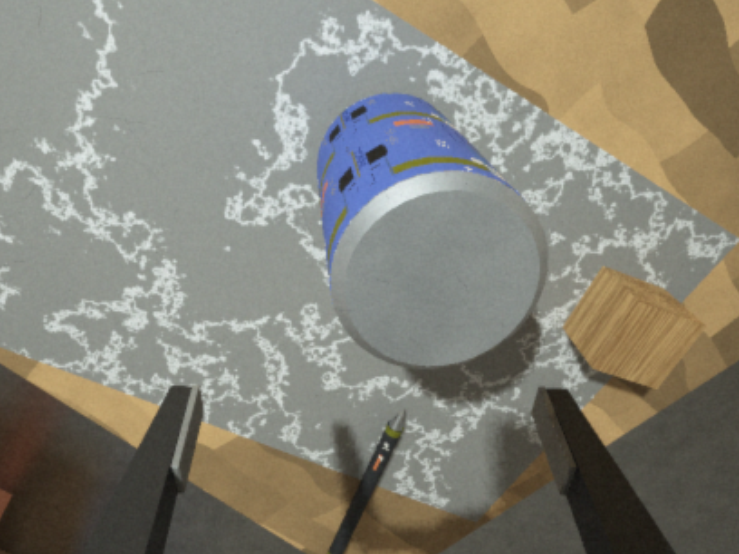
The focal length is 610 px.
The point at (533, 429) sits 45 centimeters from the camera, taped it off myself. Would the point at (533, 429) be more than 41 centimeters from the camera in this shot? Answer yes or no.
yes
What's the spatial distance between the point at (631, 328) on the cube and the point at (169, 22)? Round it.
30 centimeters
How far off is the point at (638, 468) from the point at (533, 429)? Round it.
174 centimeters
